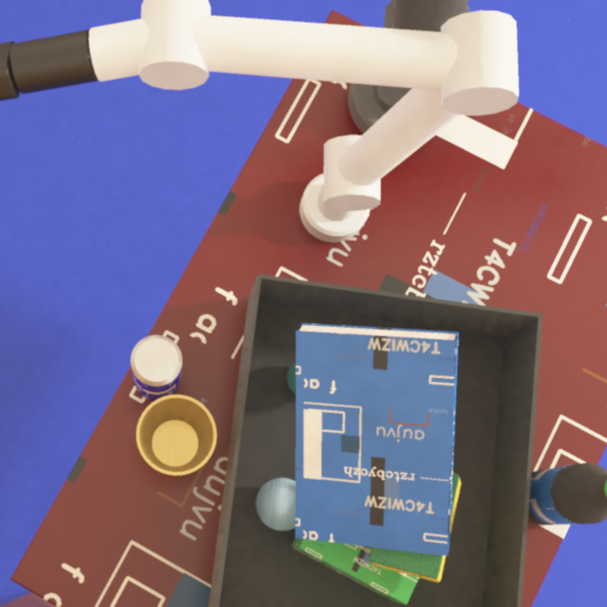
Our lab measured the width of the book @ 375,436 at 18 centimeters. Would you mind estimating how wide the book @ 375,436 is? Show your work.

Physical size = 18.0 cm, as given
Answer: 18.0 cm
